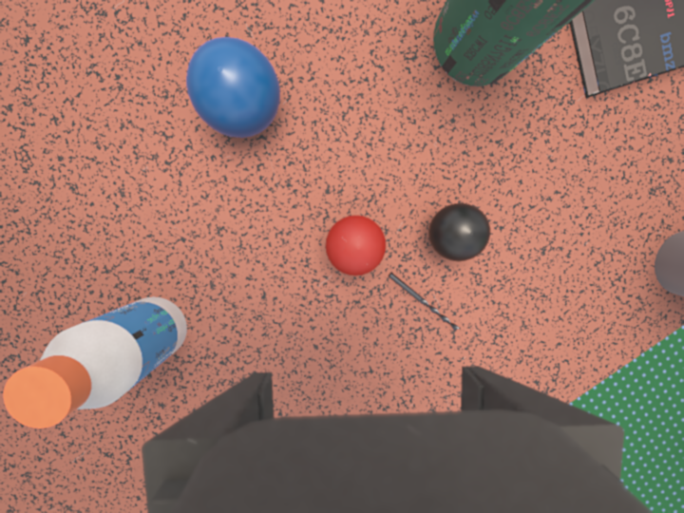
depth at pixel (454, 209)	214 mm
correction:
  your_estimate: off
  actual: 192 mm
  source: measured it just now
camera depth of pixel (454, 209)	192 mm
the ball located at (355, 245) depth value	182 mm
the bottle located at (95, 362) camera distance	147 mm
